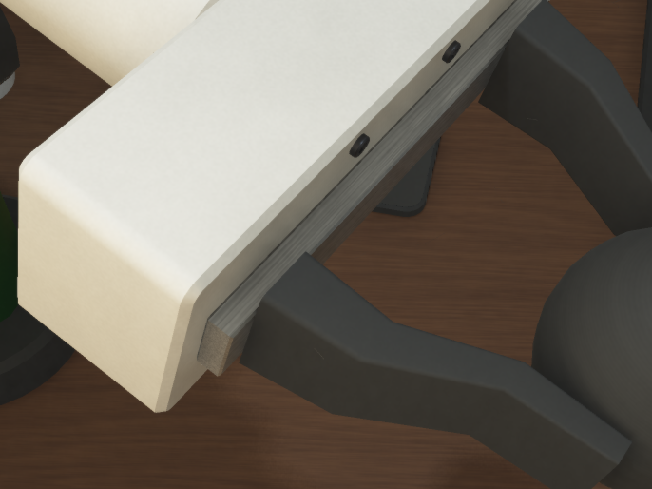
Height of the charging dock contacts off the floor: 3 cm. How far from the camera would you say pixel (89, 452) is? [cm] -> It's 61 cm away.
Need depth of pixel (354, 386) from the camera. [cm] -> Close to 23 cm.
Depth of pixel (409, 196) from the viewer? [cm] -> 68 cm or so.
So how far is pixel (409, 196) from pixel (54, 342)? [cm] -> Around 21 cm.
